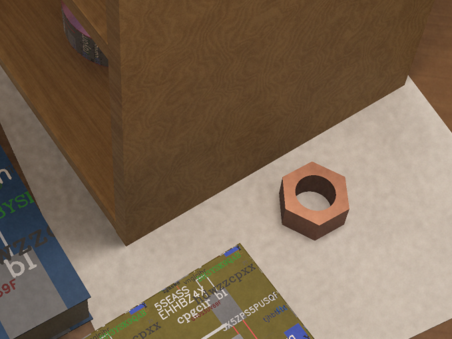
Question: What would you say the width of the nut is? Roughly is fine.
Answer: approximately 4 centimeters

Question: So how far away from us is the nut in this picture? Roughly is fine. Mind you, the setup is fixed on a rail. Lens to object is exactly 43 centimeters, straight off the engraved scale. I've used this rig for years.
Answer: 43 centimeters

